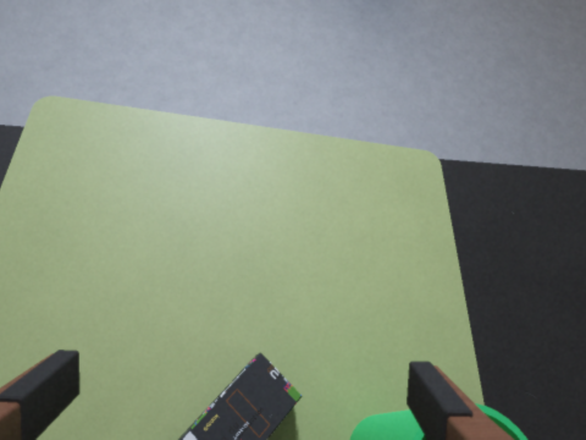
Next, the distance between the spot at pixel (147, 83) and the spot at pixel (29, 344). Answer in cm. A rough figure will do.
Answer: 138
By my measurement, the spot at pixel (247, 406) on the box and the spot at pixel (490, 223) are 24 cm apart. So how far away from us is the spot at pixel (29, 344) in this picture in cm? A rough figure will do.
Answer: 20
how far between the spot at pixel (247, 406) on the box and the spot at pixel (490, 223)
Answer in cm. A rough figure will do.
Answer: 24
